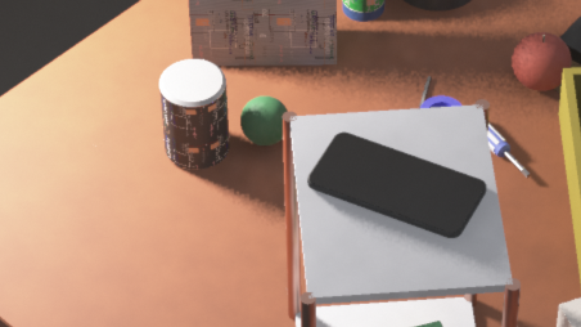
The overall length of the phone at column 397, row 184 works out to 0.16 m.
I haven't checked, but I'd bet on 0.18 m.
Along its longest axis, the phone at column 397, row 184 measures 0.16 m.
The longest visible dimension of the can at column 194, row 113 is 0.12 m.
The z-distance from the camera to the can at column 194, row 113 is 2.68 m.
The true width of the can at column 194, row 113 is 0.07 m.
